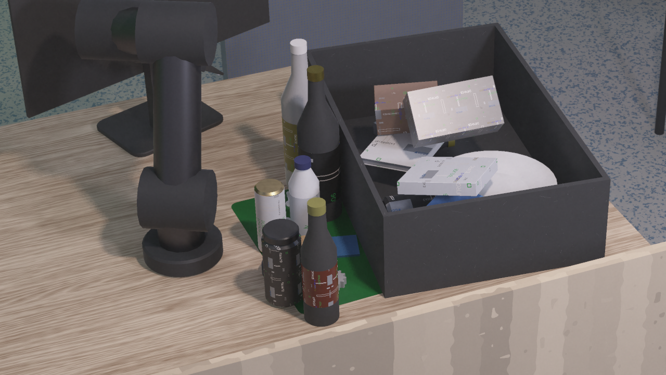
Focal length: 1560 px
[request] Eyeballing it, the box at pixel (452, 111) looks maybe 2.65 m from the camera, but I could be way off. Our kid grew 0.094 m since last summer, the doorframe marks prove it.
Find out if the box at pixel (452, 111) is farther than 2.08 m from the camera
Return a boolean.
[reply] true
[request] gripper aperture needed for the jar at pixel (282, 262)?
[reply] 0.06 m
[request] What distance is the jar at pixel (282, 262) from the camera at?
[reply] 2.6 m
